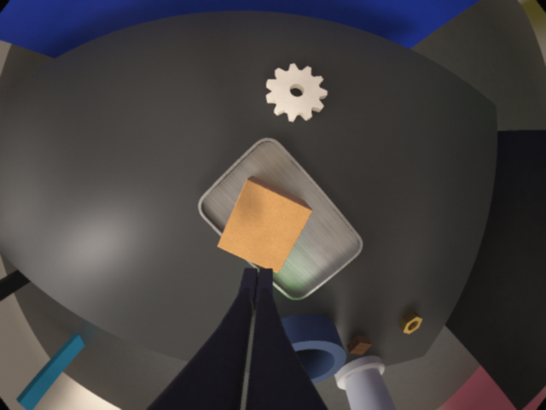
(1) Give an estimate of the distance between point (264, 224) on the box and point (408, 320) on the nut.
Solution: 27 centimeters
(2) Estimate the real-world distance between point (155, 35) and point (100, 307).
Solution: 42.7 centimeters
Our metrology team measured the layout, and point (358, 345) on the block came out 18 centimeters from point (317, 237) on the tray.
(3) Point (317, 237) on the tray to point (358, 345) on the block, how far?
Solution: 18 centimeters
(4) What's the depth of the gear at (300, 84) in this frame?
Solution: 16.9 centimeters
